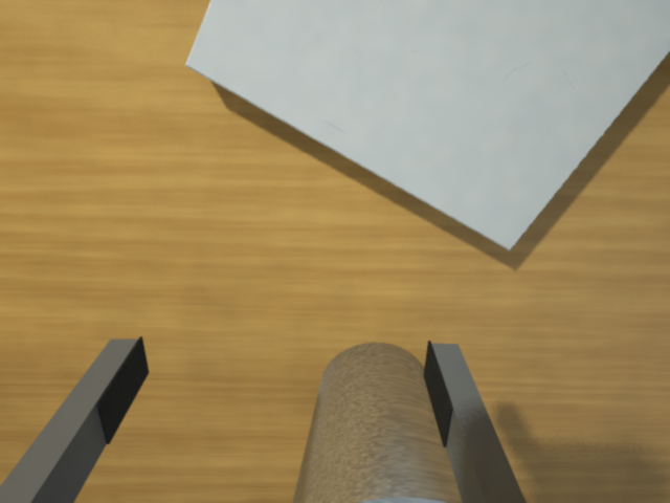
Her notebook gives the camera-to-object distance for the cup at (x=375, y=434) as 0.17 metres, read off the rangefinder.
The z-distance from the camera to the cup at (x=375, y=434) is 0.17 metres.
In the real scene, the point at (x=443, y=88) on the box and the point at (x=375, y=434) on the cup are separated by 0.132 metres, point to point.
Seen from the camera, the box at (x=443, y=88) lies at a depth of 0.164 metres.
